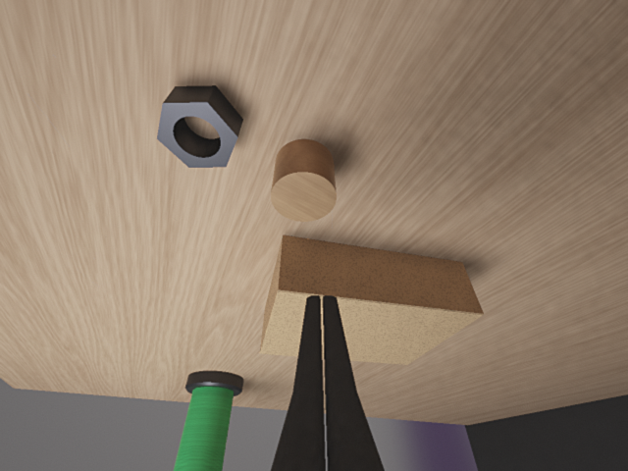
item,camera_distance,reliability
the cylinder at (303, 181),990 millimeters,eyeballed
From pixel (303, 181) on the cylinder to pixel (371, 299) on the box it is 96 millimeters.
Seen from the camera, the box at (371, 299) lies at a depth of 189 millimeters.
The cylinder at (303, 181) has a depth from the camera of 136 millimeters.
